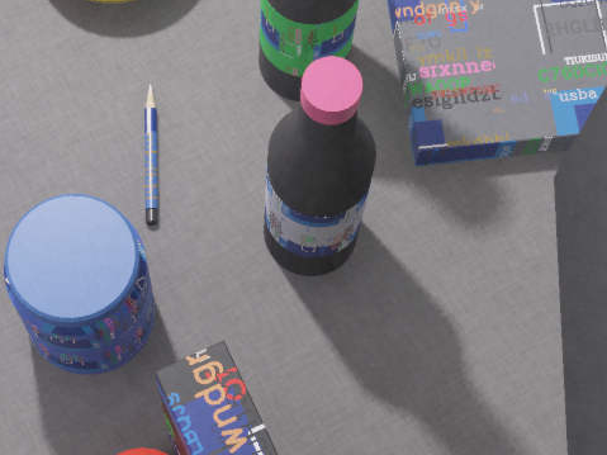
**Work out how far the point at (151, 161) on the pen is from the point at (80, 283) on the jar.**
A straight line from the point at (151, 161) on the pen to the point at (80, 283) on the jar would be 0.163 m long.

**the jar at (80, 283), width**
The jar at (80, 283) measures 0.079 m across.

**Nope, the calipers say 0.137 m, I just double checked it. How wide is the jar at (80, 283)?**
The span of the jar at (80, 283) from edge to edge is 0.137 m.

